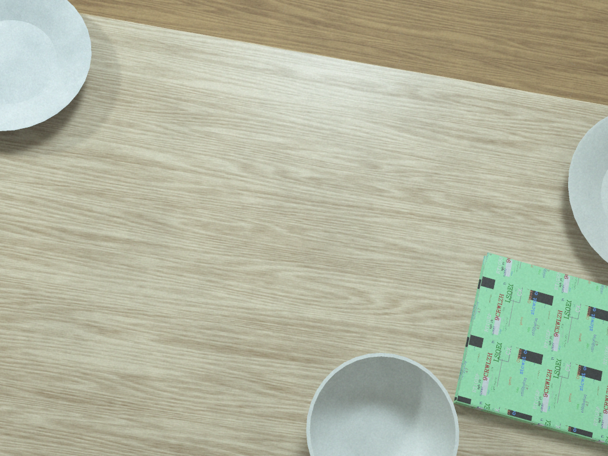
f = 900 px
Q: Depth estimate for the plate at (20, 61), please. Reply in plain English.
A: Roughly 85.1 centimeters from the viewpoint.
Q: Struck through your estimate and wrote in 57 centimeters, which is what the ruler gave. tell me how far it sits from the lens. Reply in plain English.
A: It's 57 centimeters away.
